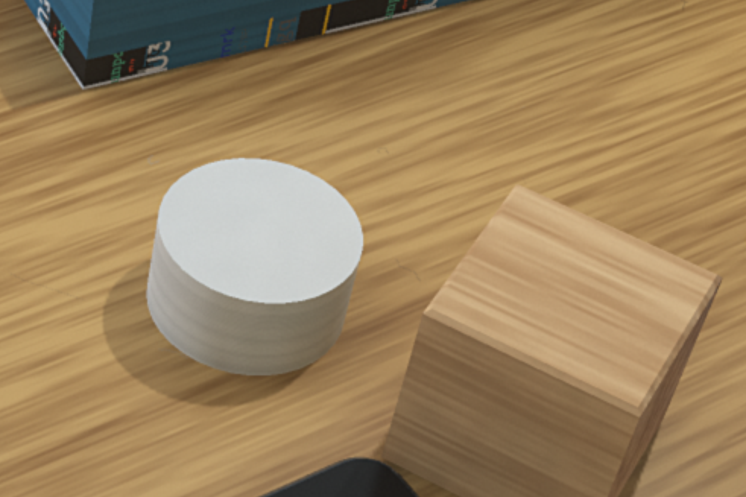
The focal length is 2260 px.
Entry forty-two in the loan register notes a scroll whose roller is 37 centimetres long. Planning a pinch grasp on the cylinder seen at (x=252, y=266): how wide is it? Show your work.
Depth ≈ 52.1 cm
Endpoints: (154, 242), (352, 291)
Apparent size = √((352 − 154)² + (291 − 242)²) = 204 px
Real size = depth × apparent size / focal length = 52.1 × 204 / 2260 = 4.7 cm
